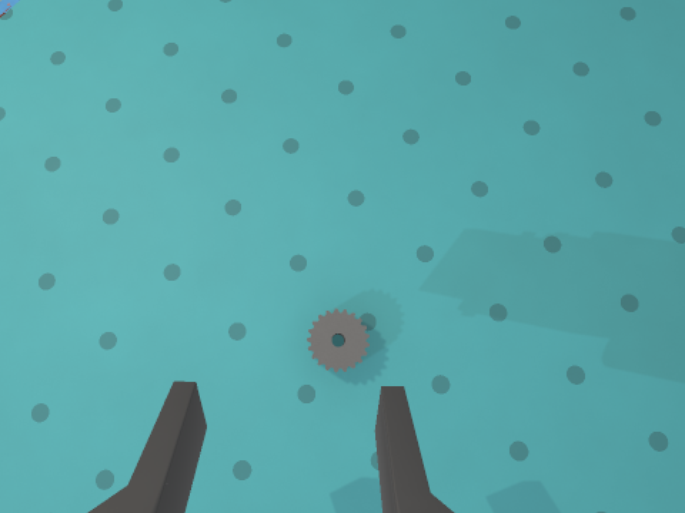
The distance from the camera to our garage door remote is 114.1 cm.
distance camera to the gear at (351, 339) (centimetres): 19.9
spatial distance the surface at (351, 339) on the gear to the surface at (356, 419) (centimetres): 4
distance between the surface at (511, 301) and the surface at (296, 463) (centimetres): 13.2
